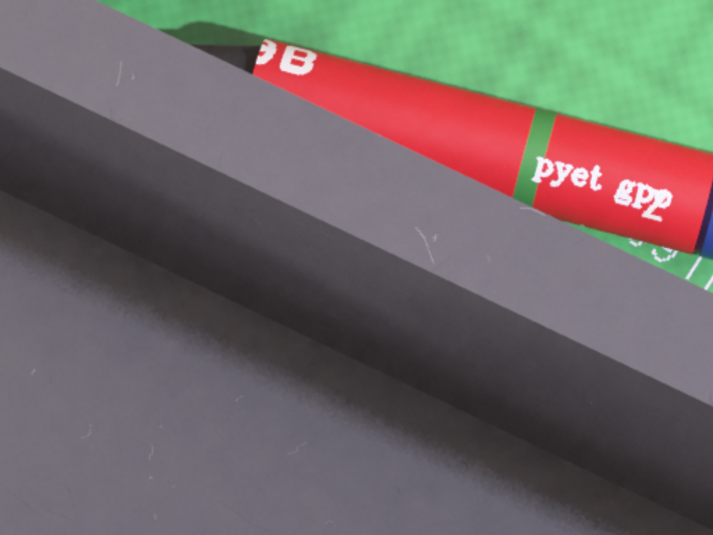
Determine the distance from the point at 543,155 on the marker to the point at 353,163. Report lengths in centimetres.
11.1 cm.
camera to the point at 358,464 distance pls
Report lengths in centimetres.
62.6 cm.
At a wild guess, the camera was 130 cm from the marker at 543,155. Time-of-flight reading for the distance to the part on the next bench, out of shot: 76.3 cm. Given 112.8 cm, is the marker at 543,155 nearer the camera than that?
Yes.
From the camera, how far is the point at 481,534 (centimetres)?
62.4 cm.
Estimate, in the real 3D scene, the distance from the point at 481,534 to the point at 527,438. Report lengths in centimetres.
1.4 cm.
